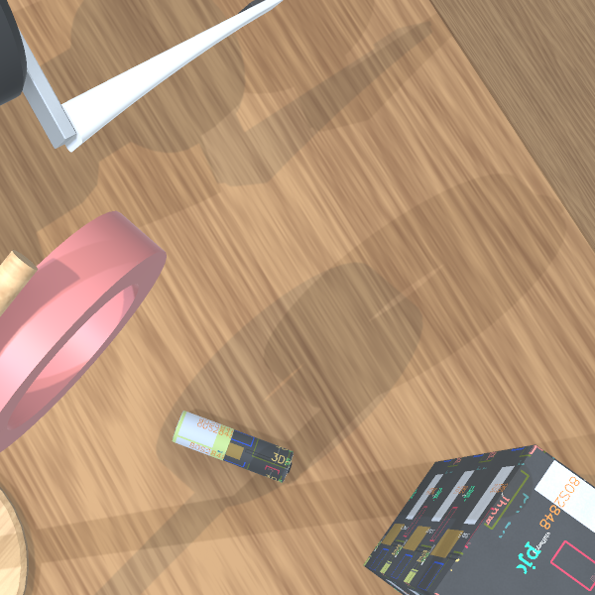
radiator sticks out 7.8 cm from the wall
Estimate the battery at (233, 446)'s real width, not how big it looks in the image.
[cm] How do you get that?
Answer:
Depth ~ 70.4 cm
Opposite edges: (228, 461), (239, 431)
Span in the image = sqrt((239 - 228)**2 + (461 - 431)**2) = 32 px
Focal length ~ 1290 px
Actual span = depth * span in the image / focal length = 70.4 * 32 / 1290 = 1.7 cm
